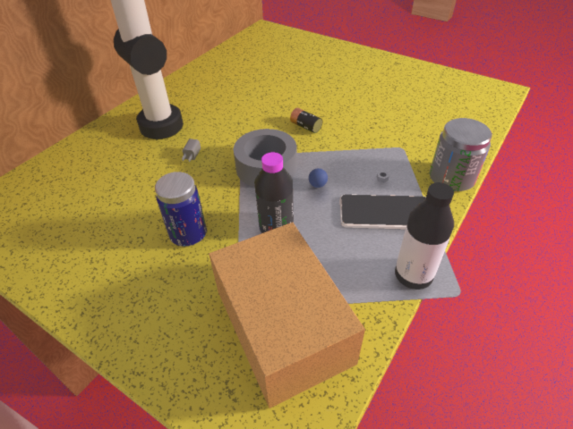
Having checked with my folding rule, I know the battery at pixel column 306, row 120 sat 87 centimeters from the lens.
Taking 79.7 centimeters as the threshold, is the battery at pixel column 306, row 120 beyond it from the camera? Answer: Yes
